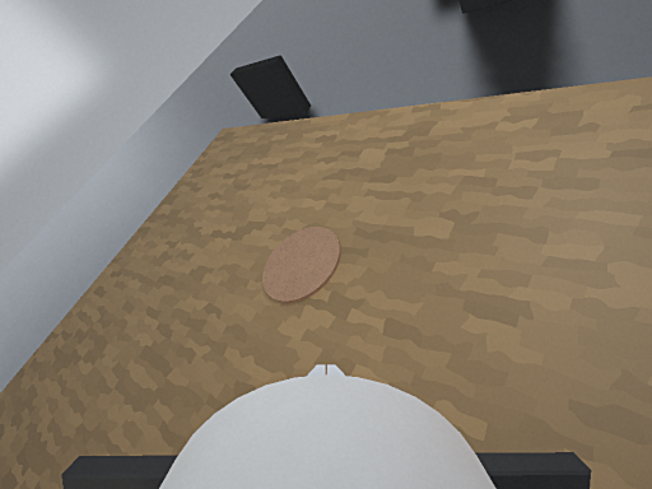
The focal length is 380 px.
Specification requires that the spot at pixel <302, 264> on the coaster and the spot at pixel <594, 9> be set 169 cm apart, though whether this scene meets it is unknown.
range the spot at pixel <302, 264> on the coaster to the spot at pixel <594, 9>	217 cm
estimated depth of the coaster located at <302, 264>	40 cm
